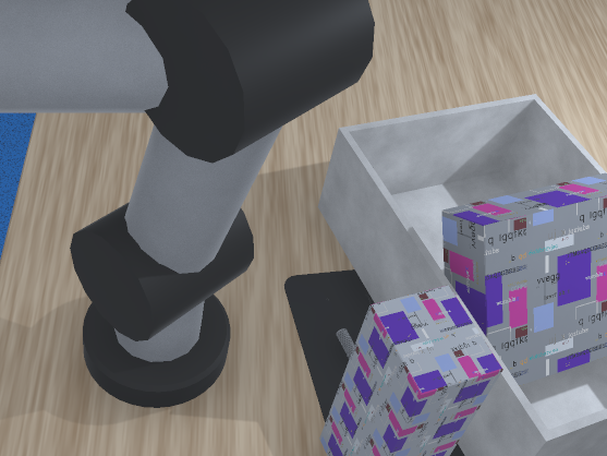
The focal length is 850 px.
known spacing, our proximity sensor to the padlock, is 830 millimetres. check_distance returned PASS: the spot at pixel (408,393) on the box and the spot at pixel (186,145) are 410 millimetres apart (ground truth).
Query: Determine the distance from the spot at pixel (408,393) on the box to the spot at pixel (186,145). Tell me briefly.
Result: That's given as 410 millimetres.
